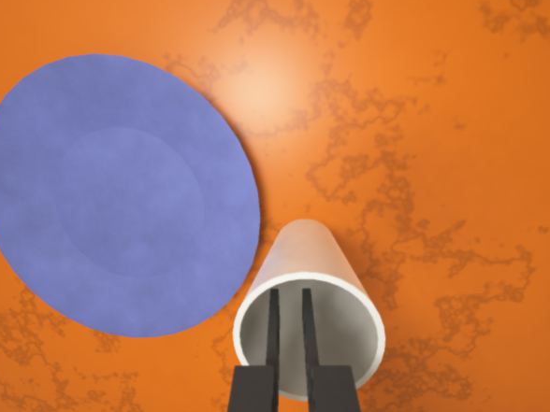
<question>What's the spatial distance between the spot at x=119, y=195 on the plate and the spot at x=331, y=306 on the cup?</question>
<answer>About 18 centimeters.</answer>
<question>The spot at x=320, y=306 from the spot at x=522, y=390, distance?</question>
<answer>Looks like 21 centimeters.</answer>
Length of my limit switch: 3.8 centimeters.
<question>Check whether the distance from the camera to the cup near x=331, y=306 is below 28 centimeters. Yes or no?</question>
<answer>Yes</answer>
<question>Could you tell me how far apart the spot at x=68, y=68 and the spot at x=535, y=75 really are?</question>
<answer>Just about 31 centimeters.</answer>
